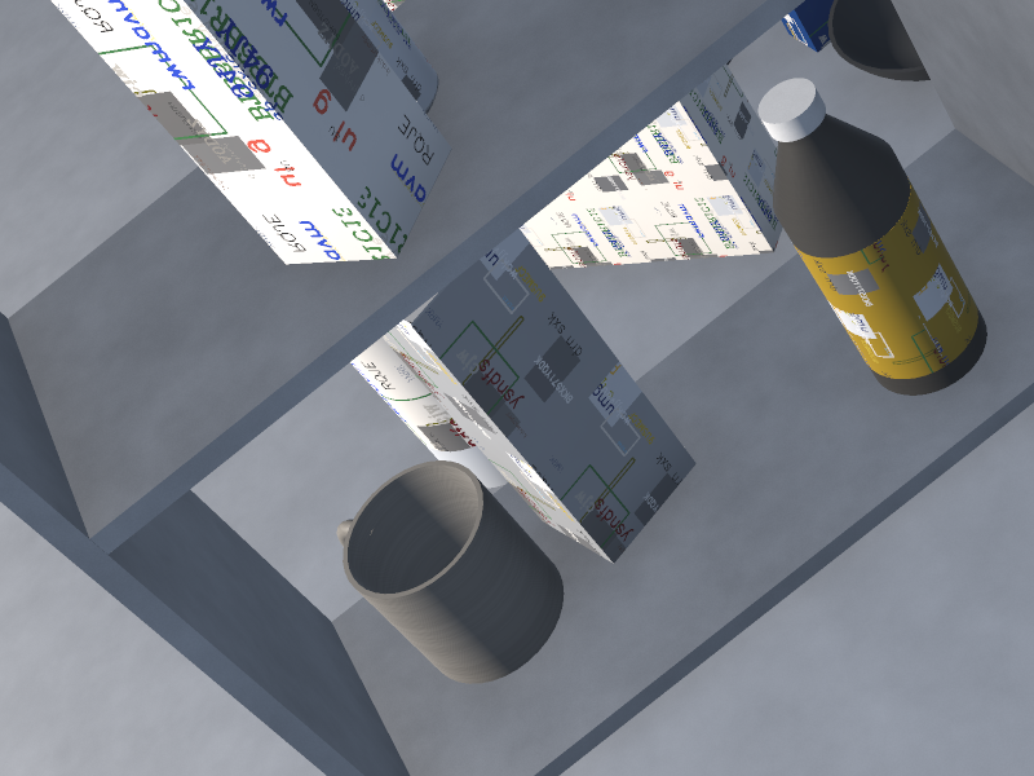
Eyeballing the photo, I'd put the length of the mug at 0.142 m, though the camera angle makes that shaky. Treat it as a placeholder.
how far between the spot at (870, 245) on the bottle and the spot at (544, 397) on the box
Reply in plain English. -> The vector from the spot at (870, 245) on the bottle to the spot at (544, 397) on the box has a length of 0.184 m.
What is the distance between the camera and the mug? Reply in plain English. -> The depth of the mug is 1.015 m.
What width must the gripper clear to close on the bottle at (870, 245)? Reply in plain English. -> Width-wise, the bottle at (870, 245) comes in at 0.066 m.
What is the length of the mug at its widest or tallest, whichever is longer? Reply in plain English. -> The overall length of the mug works out to 0.125 m.
